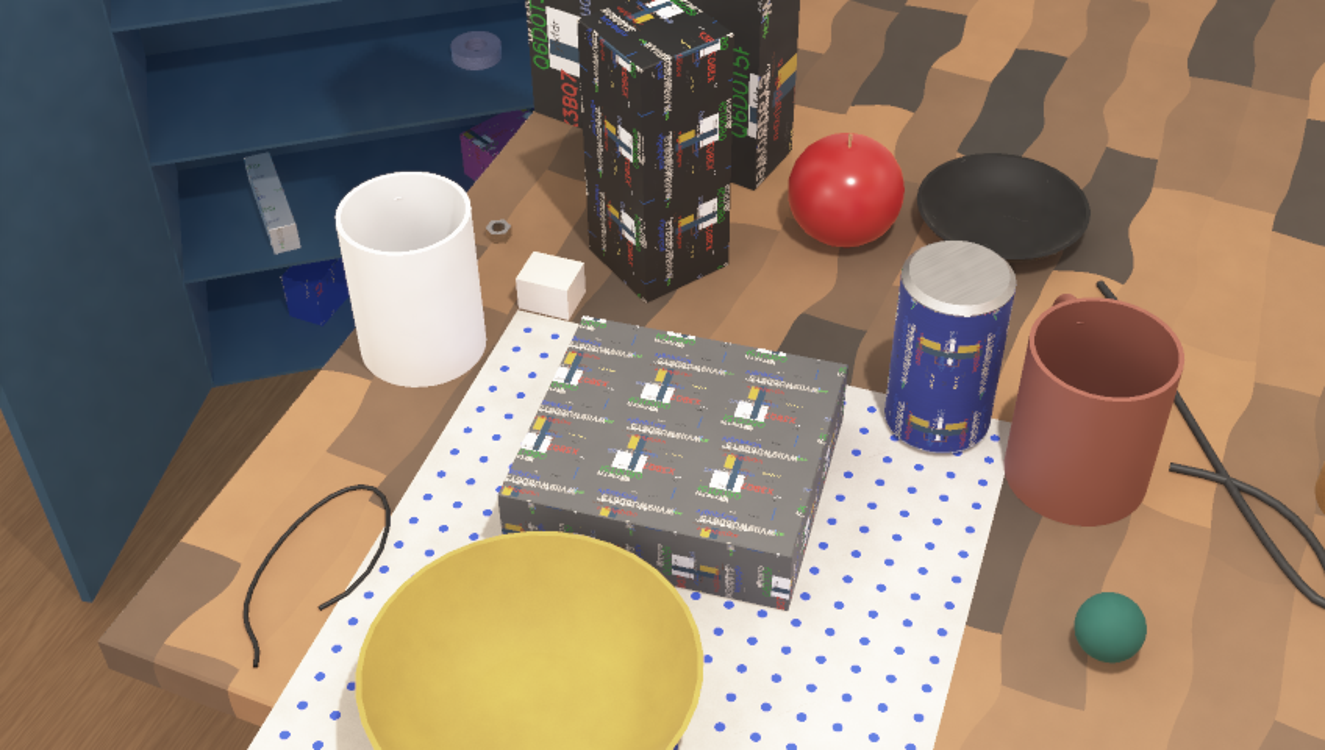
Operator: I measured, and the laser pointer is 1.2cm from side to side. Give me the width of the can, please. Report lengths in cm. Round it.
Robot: 6
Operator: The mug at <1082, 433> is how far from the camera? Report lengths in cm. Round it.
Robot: 89
